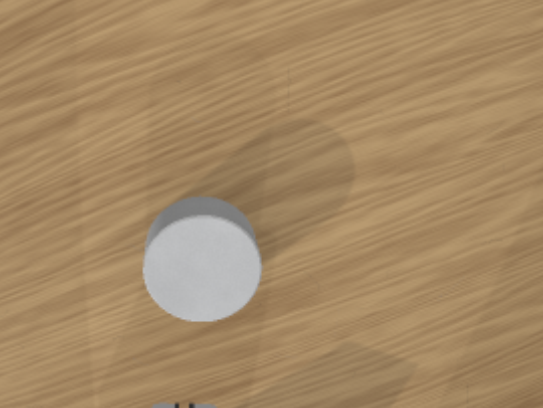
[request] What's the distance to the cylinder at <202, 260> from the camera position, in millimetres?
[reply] ~243 mm
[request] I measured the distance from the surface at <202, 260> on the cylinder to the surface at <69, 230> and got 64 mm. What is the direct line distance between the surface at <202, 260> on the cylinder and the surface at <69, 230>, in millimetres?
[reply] 64 mm
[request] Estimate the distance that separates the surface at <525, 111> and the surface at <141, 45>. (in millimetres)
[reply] ~176 mm
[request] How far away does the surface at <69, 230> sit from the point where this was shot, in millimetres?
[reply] ~277 mm
